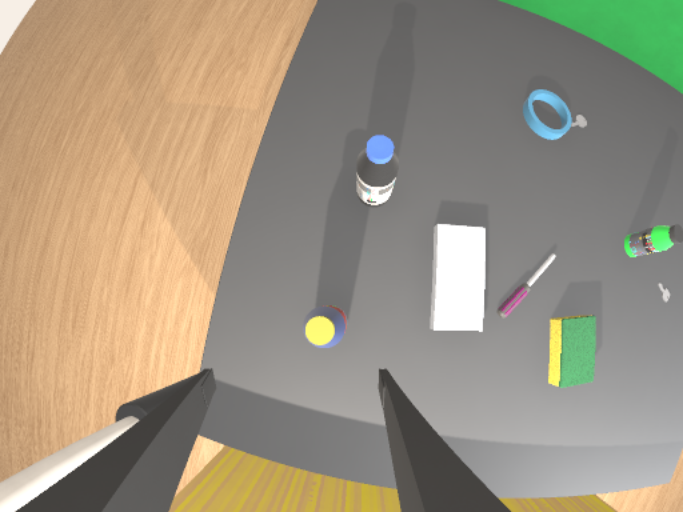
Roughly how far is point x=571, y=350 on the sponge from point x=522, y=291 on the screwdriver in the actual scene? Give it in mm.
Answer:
125 millimetres
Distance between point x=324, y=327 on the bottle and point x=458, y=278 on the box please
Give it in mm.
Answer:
222 millimetres
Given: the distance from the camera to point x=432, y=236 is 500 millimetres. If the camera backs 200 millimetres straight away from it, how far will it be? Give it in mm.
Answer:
700 millimetres
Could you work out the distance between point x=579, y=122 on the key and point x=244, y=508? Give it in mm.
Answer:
958 millimetres
